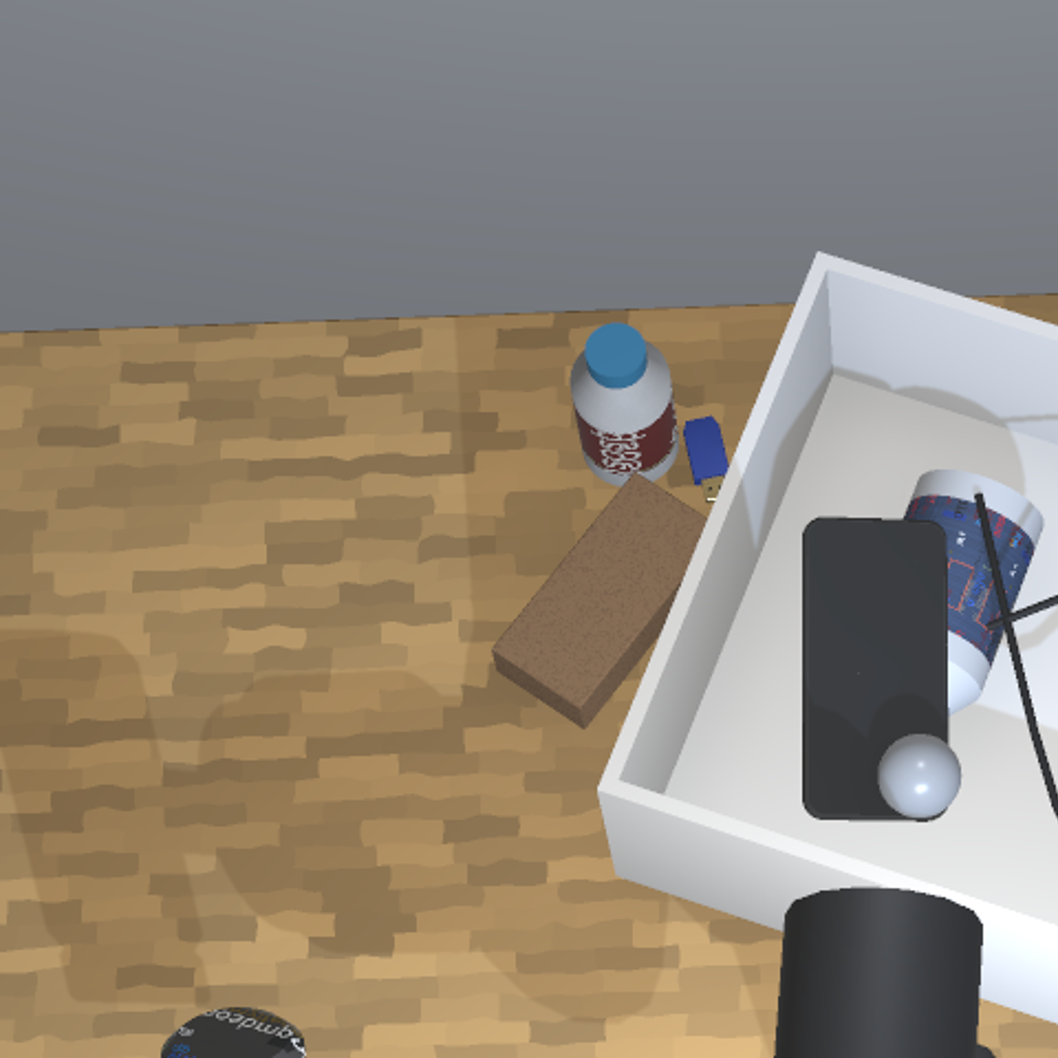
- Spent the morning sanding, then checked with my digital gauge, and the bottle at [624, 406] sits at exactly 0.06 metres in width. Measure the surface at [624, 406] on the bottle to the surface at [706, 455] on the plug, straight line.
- Approximately 0.11 metres
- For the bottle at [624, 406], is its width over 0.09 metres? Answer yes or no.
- No
